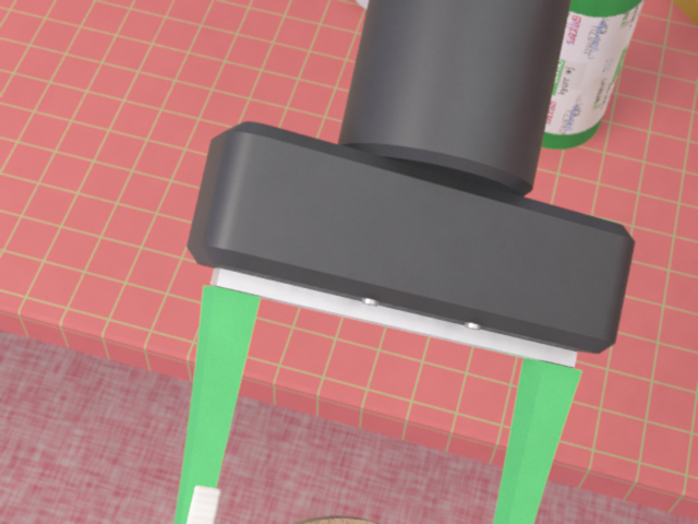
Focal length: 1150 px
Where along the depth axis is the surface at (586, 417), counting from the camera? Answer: 59.6 cm
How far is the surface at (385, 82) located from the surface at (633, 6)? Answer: 30.3 cm
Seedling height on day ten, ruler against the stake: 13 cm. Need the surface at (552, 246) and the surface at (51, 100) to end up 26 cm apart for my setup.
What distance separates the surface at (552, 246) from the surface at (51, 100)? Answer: 43 cm
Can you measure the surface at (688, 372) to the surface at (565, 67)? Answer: 17.8 cm
